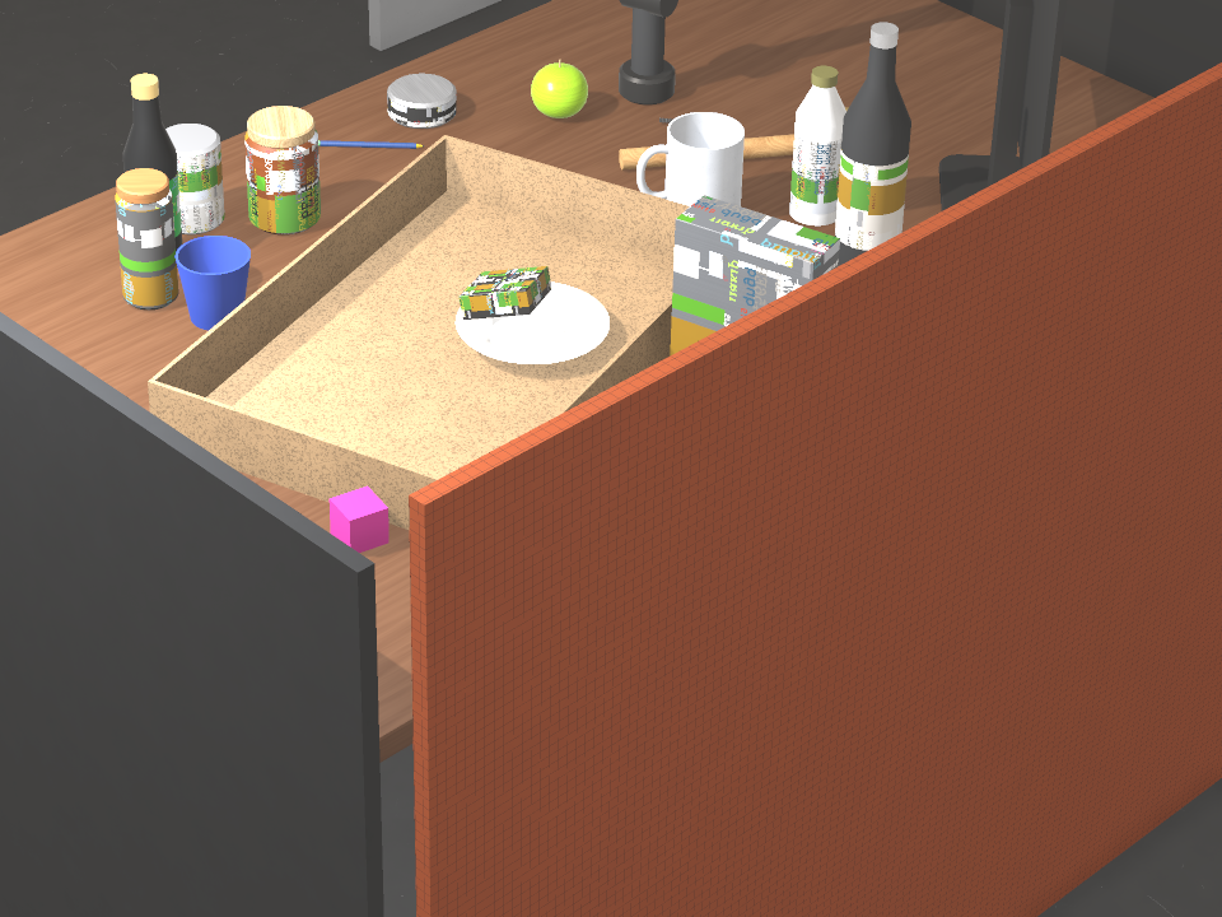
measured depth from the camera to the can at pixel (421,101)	3.86 metres
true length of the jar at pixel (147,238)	0.16 metres
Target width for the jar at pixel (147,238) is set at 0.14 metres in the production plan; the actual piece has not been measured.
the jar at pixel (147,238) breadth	0.06 metres
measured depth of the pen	3.83 metres
